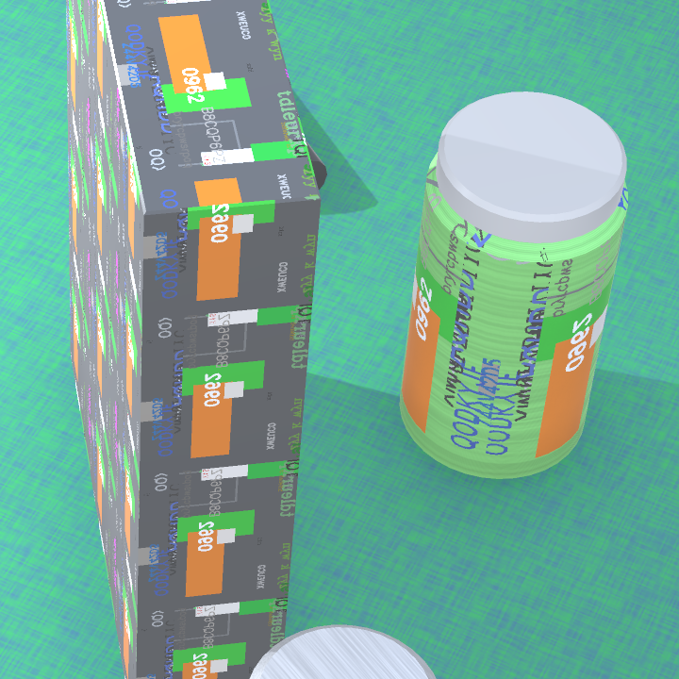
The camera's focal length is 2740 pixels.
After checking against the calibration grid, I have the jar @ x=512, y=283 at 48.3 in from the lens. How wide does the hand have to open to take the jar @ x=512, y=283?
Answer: 3.5 in.
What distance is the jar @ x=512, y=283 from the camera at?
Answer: 48.3 in.
